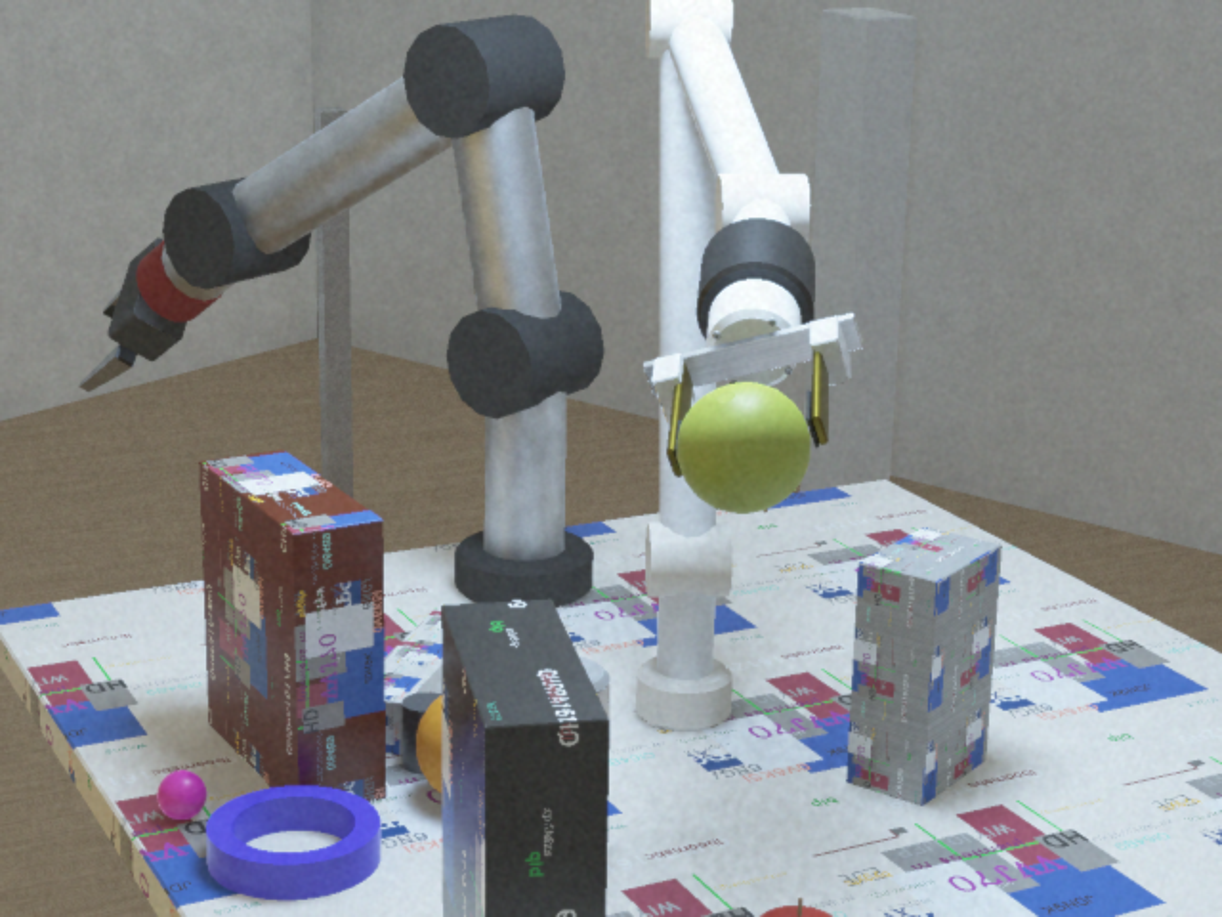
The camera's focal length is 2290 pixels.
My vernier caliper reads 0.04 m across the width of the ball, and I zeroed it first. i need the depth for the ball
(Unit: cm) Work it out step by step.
Physical size ~ 4.0 cm (your figure)
Edges: (157, 794), (205, 794)
Size in the image = 205 - 157 = 48 px
Depth = focal length * physical size / size in the image = 2290 * 4.0 / 48 = 190.8 cm
